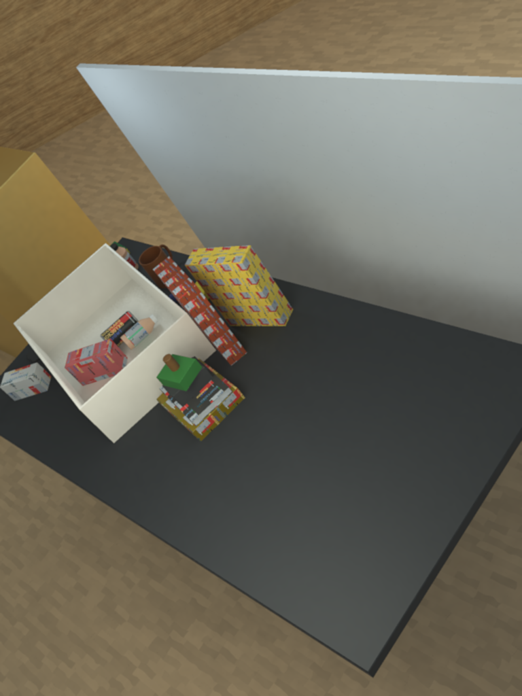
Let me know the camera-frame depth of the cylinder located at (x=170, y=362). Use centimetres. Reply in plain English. About 236 cm.
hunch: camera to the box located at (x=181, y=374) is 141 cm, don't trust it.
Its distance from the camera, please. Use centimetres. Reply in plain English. Roughly 237 cm from the viewpoint.
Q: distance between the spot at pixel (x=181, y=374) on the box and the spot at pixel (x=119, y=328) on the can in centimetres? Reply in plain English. I'd say 52 cm.
